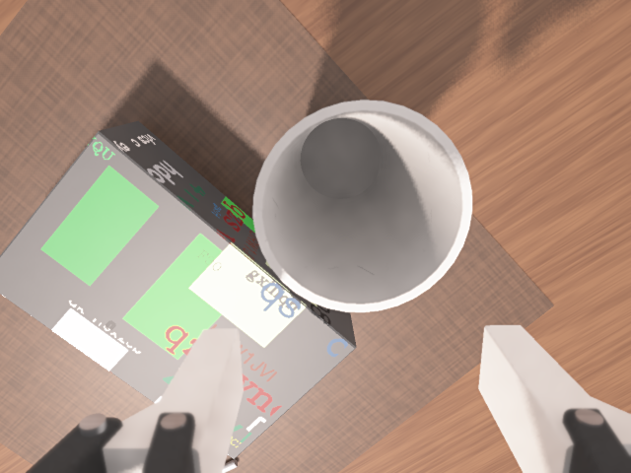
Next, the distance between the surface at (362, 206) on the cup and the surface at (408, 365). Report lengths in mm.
116mm

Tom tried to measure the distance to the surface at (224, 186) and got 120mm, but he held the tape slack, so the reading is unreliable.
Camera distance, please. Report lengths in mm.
263mm

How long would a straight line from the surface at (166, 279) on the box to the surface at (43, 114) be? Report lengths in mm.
113mm

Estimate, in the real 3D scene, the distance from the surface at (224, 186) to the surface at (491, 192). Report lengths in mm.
148mm

